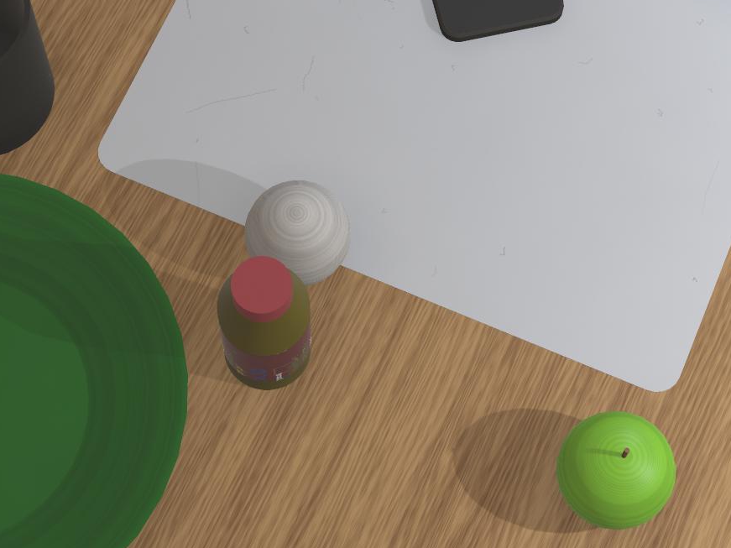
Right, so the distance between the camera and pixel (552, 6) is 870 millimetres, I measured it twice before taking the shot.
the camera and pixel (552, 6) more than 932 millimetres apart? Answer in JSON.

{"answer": false}

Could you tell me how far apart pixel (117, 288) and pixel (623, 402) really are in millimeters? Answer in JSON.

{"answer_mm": 230}

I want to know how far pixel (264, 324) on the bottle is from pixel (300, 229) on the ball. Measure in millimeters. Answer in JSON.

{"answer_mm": 57}

